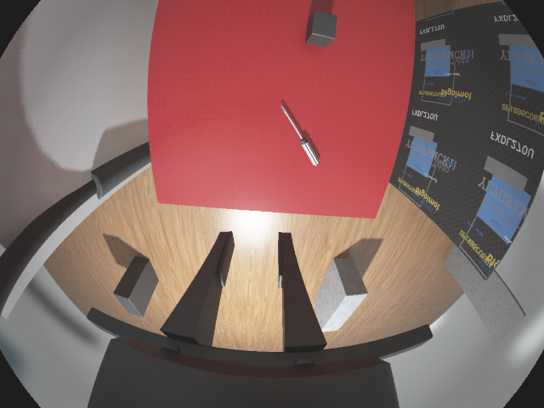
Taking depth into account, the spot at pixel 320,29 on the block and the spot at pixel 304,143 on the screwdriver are 206 mm apart.
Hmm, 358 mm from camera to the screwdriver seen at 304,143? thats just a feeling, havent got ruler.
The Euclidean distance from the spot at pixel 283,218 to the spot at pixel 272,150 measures 839 mm.
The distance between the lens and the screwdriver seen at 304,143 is 336 mm.
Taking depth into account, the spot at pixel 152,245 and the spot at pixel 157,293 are 770 mm apart.
